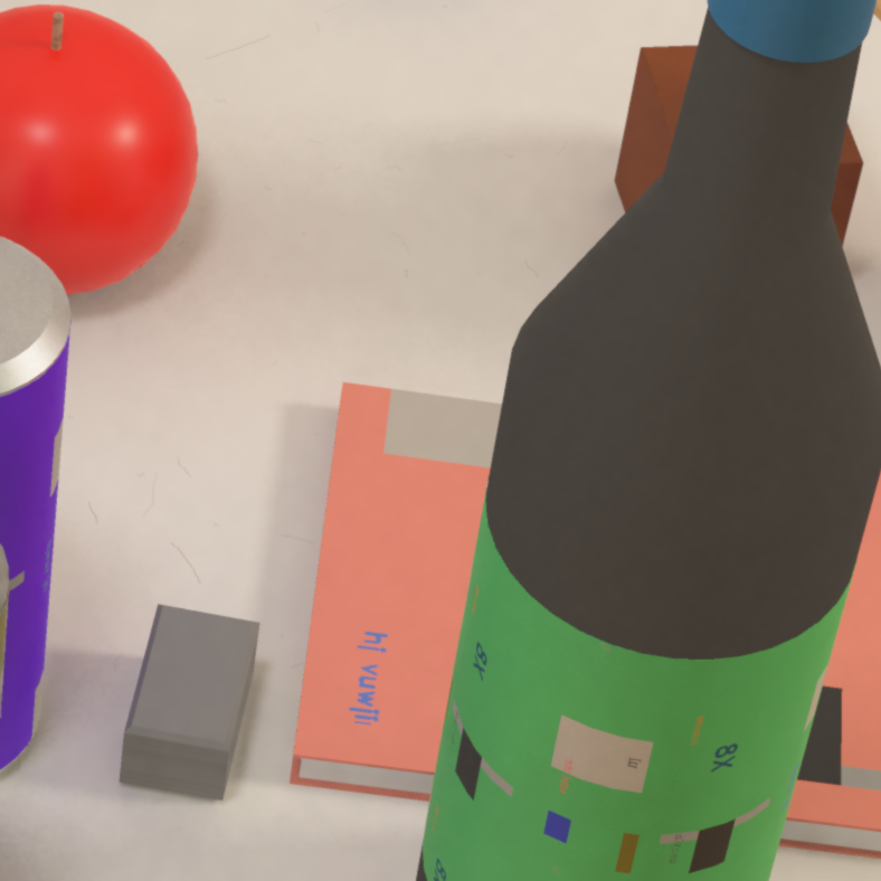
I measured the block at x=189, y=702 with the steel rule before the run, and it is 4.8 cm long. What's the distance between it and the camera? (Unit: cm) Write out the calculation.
Real size ≈ 4.8 cm (your figure)
Edges: (168, 790), (209, 613)
Size in the image = √((209 − 168)² + (790 − 613)²) = 182 px
Focal length ≈ 4210 px
Depth = focal length × real size / size in the image = 4210 × 4.8 / 182 = 111.0 cm
